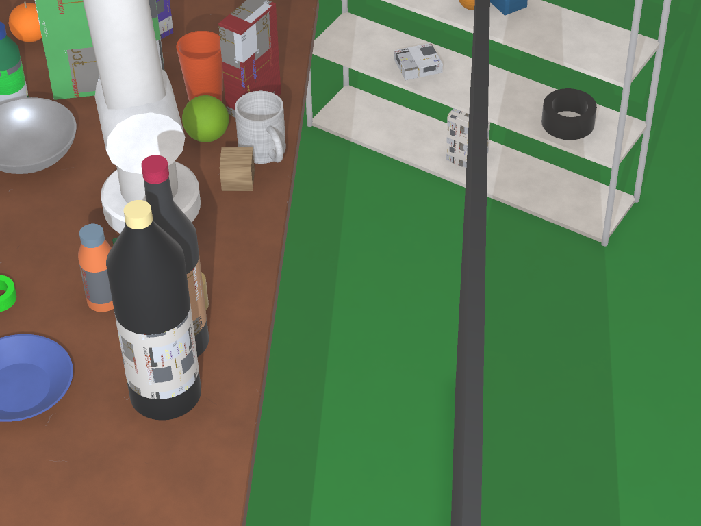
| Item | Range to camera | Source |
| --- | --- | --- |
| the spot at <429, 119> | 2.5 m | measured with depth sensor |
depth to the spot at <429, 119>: 2.5 m
